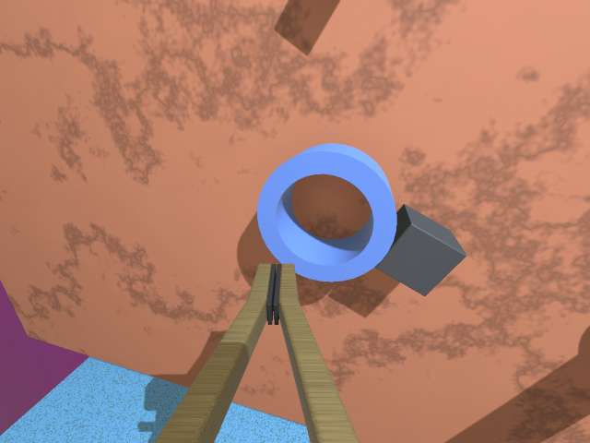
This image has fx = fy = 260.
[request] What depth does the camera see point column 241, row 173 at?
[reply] 10.1 inches
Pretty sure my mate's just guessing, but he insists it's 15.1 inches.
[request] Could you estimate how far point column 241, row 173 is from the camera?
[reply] 10.1 inches
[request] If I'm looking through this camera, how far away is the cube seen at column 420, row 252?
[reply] 7.6 inches
